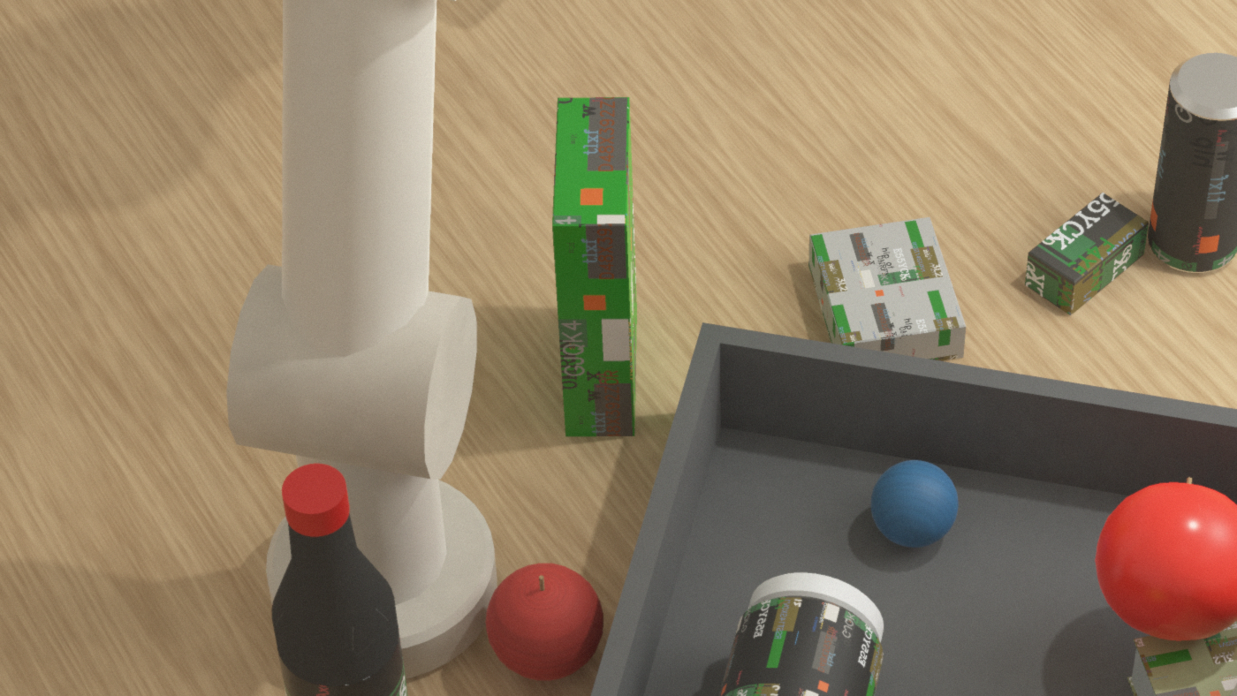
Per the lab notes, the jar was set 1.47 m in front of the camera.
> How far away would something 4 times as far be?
5.88 m
